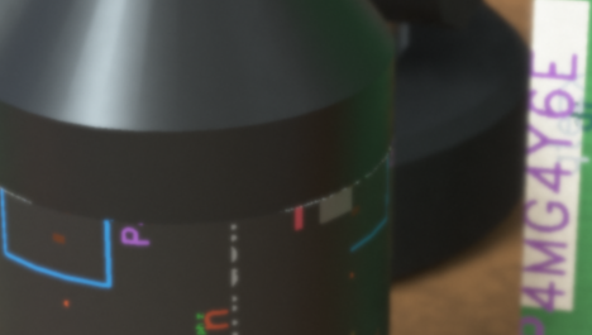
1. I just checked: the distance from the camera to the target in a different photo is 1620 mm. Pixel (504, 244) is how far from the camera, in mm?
roughly 554 mm
